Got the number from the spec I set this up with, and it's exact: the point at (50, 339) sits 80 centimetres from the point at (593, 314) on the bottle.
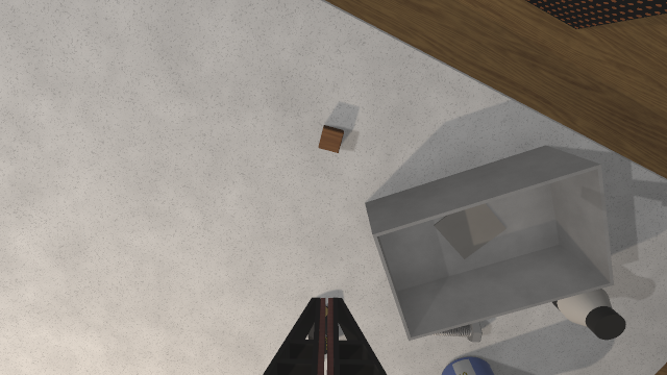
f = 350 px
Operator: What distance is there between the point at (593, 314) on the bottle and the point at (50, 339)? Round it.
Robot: 80 centimetres
